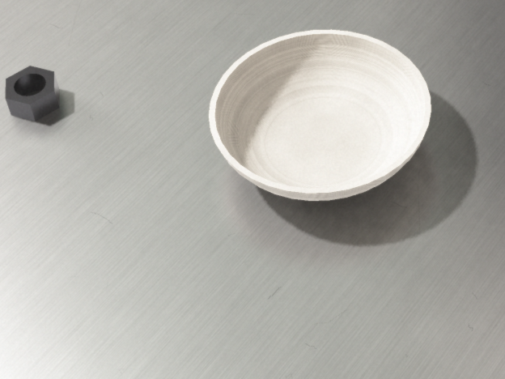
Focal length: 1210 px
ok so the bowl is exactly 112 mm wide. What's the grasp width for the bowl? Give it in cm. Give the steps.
Physical span ≈ 11.2 cm (as stated)
So the width is 11.2 cm.
